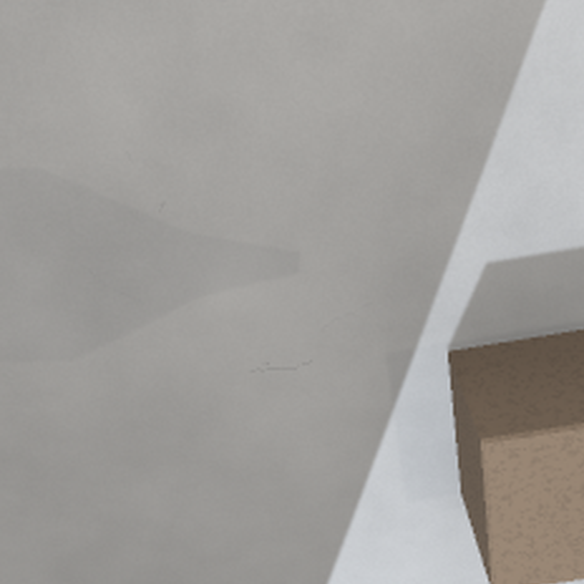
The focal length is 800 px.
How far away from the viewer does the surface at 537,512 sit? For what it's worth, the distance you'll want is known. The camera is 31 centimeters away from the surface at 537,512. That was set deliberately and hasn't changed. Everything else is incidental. 31 centimeters
